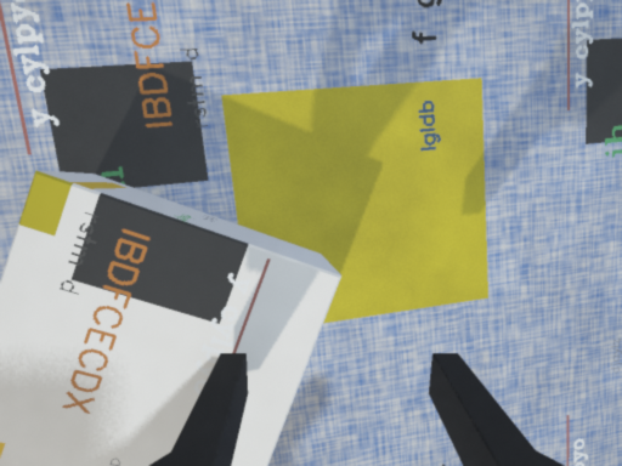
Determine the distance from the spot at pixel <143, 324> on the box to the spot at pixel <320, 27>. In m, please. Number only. 0.129
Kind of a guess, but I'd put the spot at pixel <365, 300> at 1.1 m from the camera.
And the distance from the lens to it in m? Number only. 0.168
